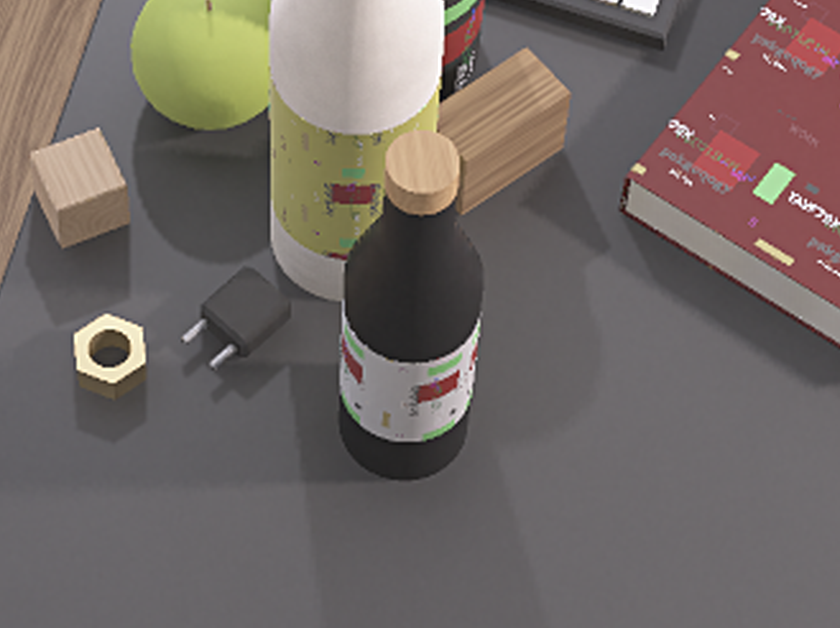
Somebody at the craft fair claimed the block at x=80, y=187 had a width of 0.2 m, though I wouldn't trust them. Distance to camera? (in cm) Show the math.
Real span ~ 3.9 cm
Edges: (41, 202), (118, 173)
Apparent span = sqrt((118 - 41)**2 + (202 - 173)**2) = 82 px
Focal length ~ 3020 px
Depth = focal length * real span / apparent span = 3020 * 3.9 / 82 = 143.6 cm
